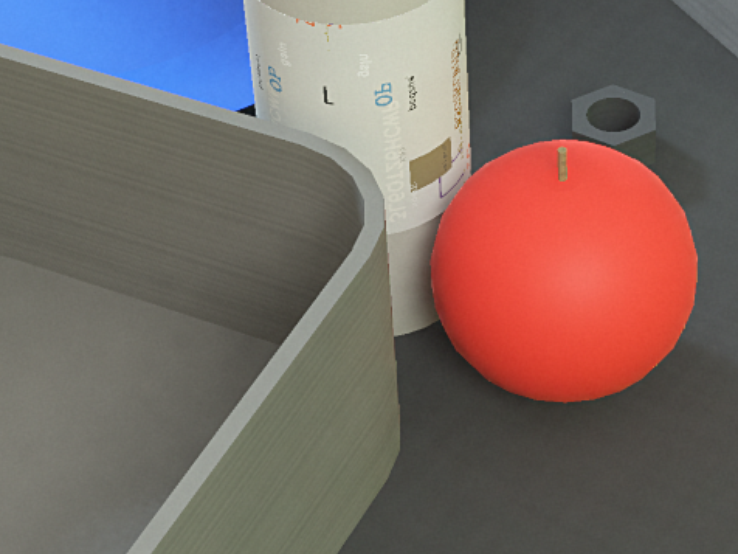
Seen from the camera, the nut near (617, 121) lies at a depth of 84.8 cm.
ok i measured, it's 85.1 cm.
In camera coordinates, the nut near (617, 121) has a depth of 85.1 cm.
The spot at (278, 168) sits 73.8 cm from the camera.
